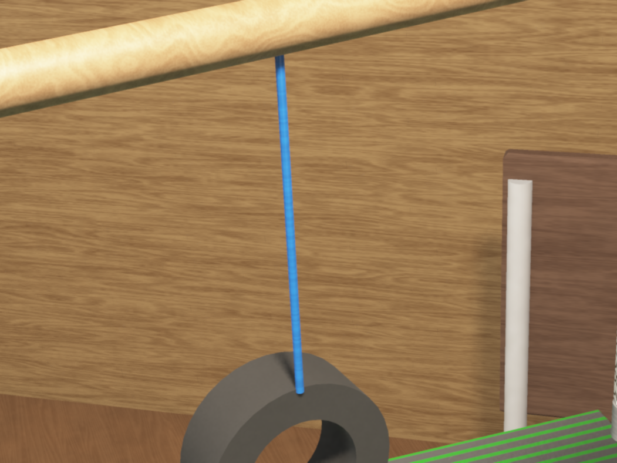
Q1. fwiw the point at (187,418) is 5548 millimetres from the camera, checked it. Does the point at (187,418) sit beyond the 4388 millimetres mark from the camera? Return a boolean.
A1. True

